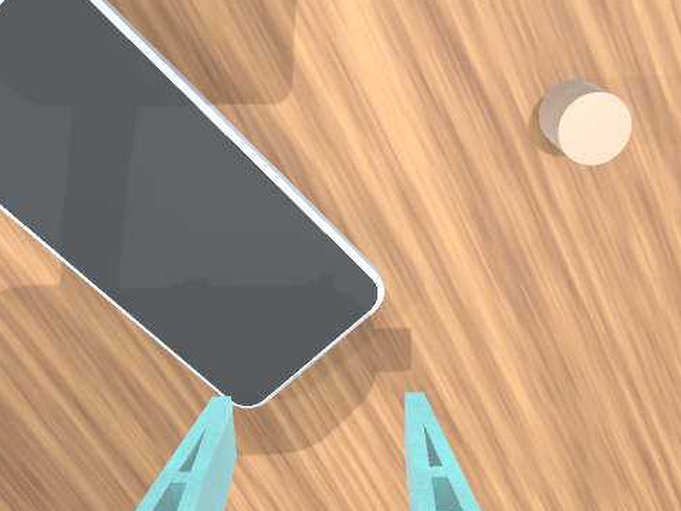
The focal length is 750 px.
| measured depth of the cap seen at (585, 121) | 217mm. |
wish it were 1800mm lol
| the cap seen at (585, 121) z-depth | 217mm. |
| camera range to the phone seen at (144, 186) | 240mm. |
